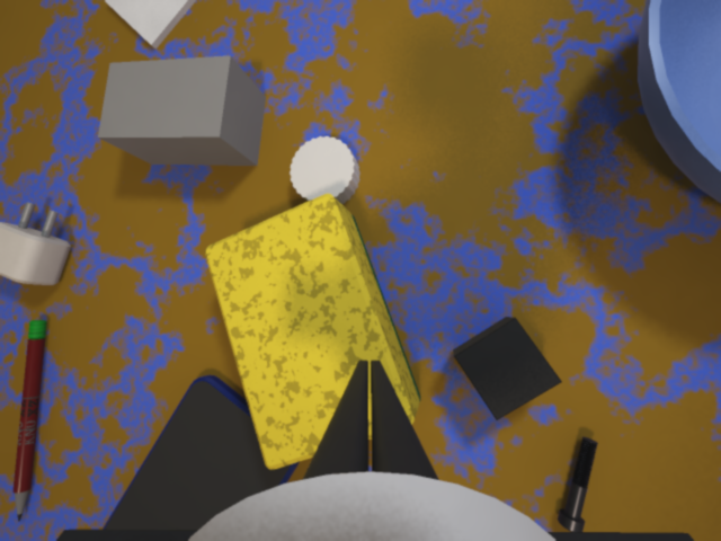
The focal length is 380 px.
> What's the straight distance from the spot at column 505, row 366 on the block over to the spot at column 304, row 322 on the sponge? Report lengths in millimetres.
about 79 mm
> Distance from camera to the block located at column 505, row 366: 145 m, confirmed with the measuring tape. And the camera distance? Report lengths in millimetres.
145 m can't be right. It looks like about 145 mm.
